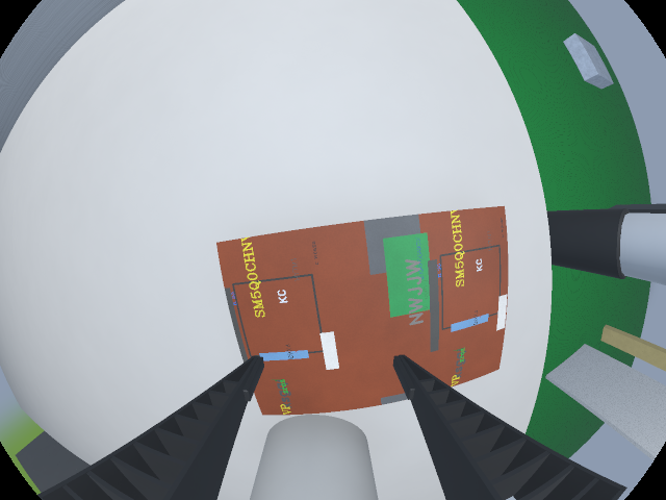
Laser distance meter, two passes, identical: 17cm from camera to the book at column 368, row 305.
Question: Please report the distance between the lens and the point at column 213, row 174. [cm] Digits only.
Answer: 18.5

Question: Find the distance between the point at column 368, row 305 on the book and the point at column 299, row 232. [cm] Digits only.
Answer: 7.3

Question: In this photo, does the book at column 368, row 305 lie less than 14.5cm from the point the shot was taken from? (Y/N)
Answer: N.

